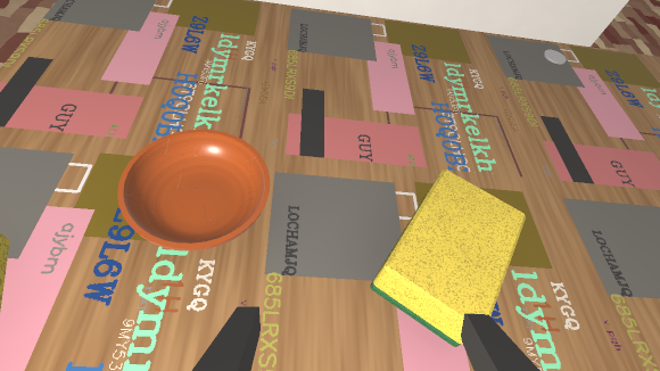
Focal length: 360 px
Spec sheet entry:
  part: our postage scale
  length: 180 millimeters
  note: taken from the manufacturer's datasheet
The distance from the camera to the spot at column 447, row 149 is 297 millimeters.
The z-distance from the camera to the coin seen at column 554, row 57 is 406 millimeters.
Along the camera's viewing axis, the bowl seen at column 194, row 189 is 231 millimeters out.
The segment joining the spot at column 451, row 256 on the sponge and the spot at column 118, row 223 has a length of 195 millimeters.
